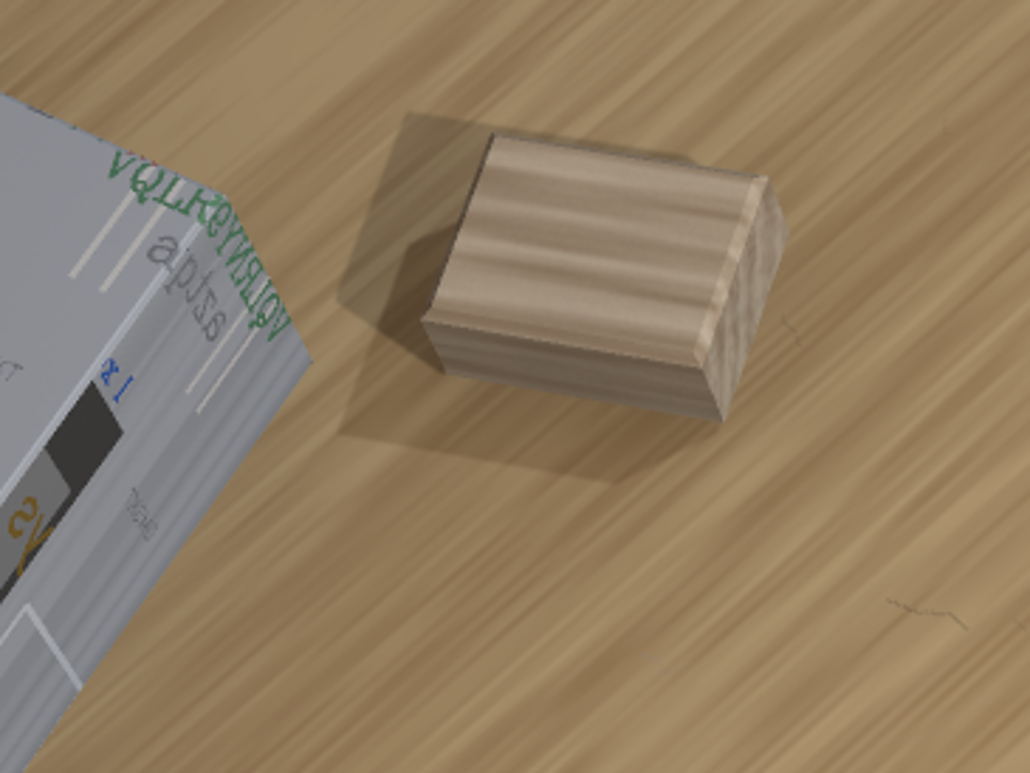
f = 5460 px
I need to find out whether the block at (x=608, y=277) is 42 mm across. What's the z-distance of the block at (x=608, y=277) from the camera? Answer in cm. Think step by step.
Physical size ≈ 4.0 cm
Edge pixels: (451, 247), (762, 302)
Size in pixels = √((762 − 451)² + (302 − 247)²) = 316 px
Distance from the camera = focal length × physical size ÷ size in pixels = 5460 × 4.0 ÷ 316 = 69.1 cm
